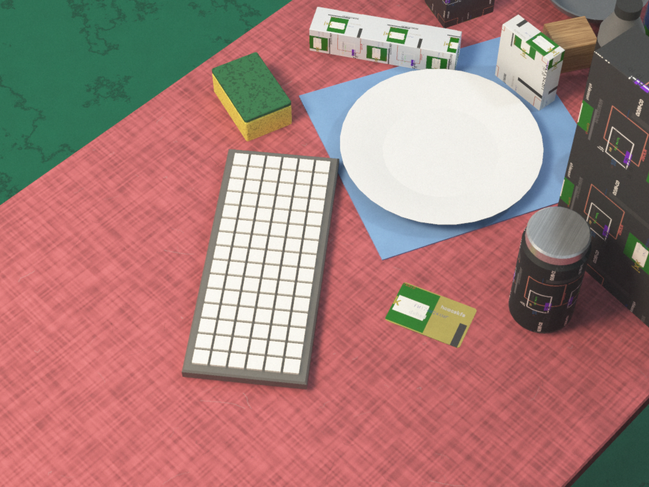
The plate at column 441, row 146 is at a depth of 1.5 meters.
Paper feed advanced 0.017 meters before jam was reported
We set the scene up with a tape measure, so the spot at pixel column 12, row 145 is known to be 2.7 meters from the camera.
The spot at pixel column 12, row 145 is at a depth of 2.7 meters.
